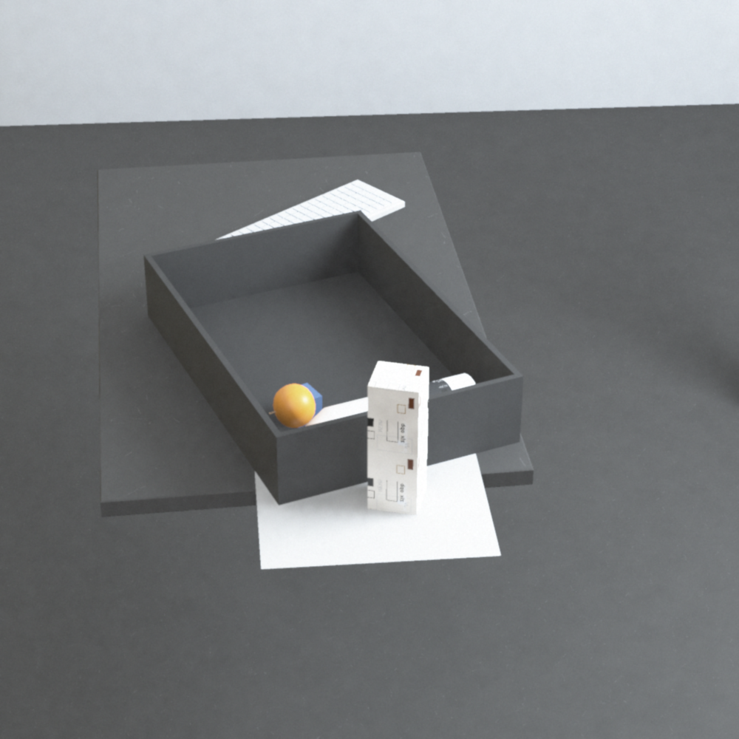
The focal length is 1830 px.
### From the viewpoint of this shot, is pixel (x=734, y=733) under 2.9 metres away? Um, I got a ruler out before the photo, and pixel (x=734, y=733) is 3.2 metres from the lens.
No

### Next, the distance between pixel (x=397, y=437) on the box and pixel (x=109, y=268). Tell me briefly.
0.89 metres

